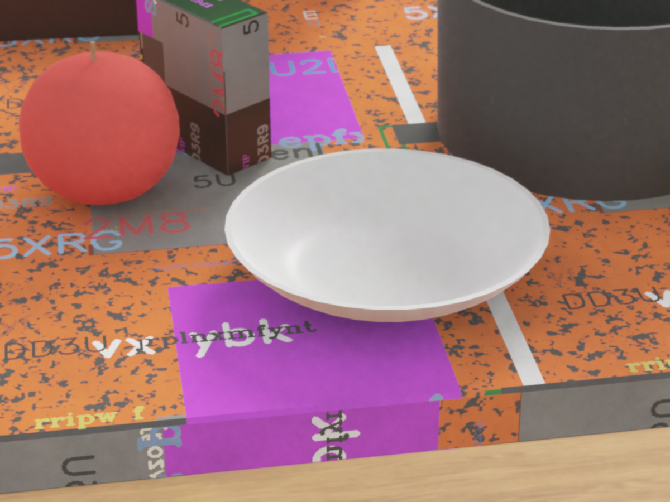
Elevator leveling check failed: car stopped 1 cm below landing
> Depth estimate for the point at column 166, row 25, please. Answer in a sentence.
That's 89.7 cm.
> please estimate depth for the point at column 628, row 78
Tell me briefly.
Estimated at 84.3 cm.
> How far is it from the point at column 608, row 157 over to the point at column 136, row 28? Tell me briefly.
33.4 cm or so.
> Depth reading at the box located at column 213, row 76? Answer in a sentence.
The depth is 88.1 cm.
